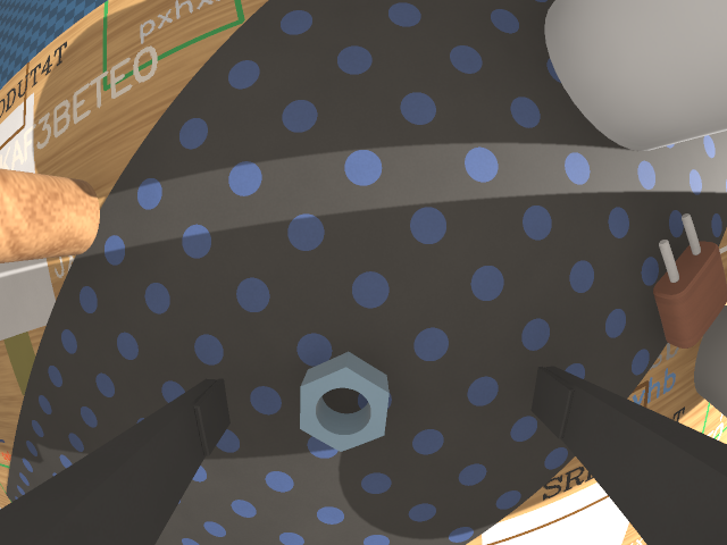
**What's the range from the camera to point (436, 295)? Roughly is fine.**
11 cm

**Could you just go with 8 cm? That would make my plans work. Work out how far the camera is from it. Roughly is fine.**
11 cm

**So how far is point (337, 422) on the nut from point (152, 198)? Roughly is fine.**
10 cm

